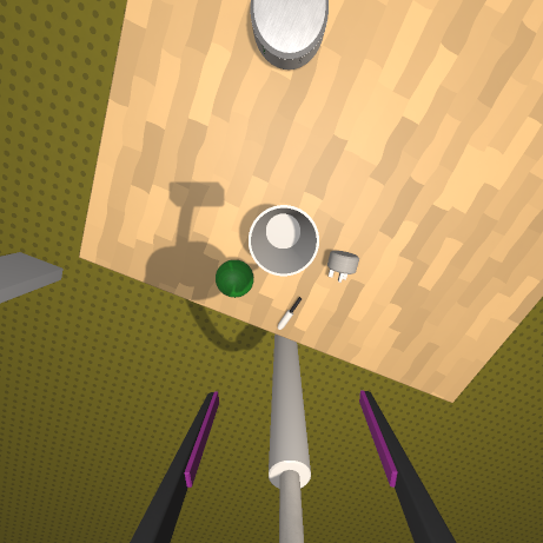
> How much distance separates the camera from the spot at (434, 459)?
1.72 m.
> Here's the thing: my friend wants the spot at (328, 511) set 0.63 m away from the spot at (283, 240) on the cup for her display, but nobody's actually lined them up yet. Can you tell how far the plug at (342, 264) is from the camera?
0.36 m.
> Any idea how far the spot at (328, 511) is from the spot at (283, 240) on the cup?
2.52 m.
